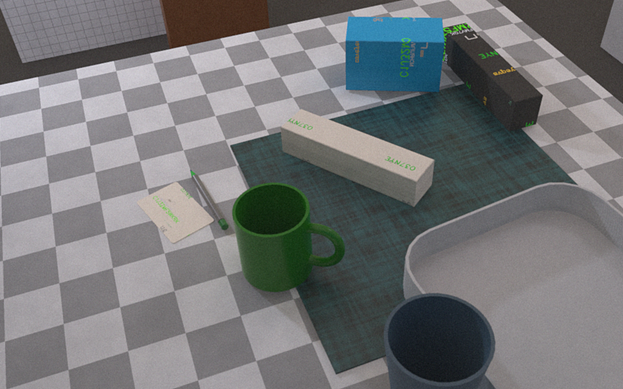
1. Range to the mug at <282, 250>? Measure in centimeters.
62.1 centimetres.
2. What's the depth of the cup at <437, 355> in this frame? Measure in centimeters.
55.5 centimetres.
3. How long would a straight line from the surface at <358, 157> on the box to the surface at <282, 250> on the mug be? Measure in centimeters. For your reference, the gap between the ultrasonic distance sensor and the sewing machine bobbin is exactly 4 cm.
17.7 centimetres.
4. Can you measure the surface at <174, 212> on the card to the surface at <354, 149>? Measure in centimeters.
21.7 centimetres.
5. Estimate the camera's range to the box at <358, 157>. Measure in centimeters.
74.6 centimetres.
